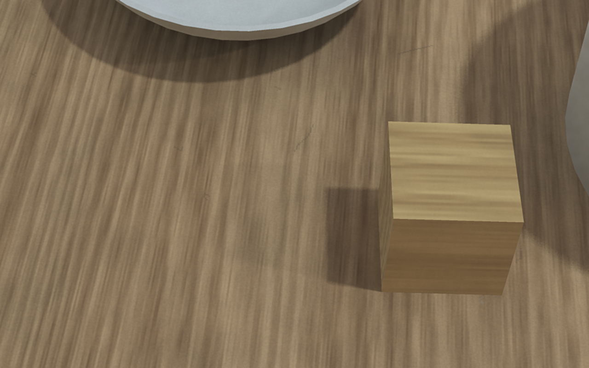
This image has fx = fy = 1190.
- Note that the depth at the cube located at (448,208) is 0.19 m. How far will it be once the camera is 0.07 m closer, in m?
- 0.12 m.
